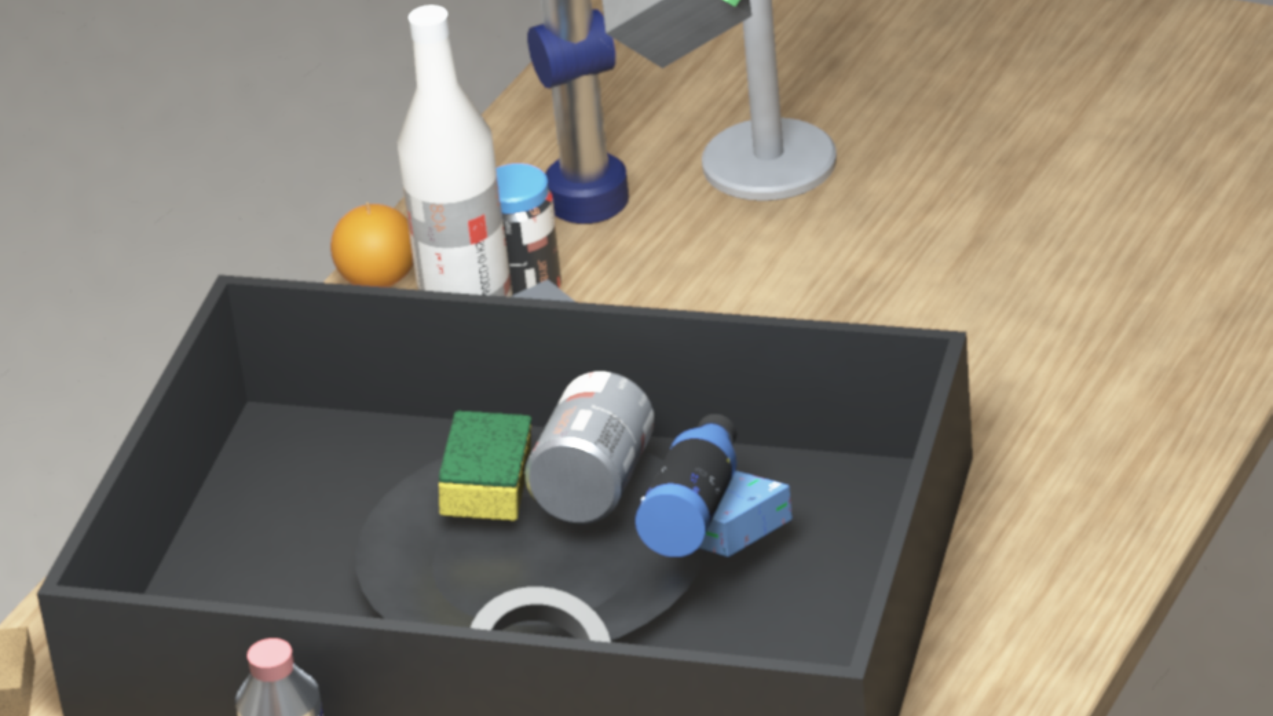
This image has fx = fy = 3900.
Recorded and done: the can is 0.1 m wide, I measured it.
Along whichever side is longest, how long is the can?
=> 0.17 m
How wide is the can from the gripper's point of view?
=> 0.1 m
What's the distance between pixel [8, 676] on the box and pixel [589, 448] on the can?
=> 0.63 m
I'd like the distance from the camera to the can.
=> 3.97 m
